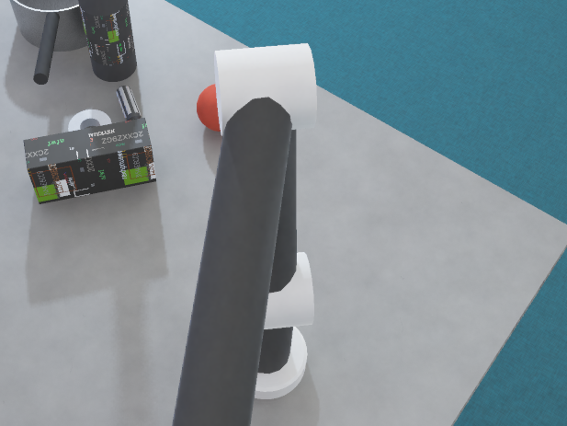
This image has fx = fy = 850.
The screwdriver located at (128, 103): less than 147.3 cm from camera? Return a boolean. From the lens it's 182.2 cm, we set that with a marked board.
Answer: False
